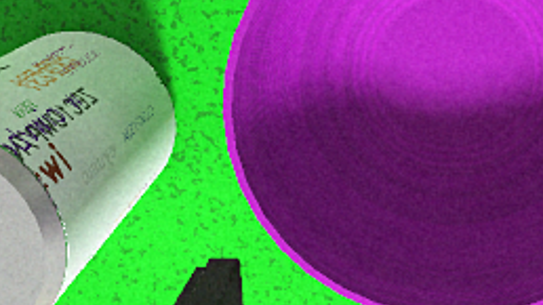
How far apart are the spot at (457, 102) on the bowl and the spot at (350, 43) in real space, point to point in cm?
~5 cm
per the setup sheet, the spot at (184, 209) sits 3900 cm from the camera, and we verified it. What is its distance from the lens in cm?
Roughly 36.3 cm. The 3900 cm figure must have the wrong number or unit.
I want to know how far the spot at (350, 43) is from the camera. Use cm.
~31.3 cm
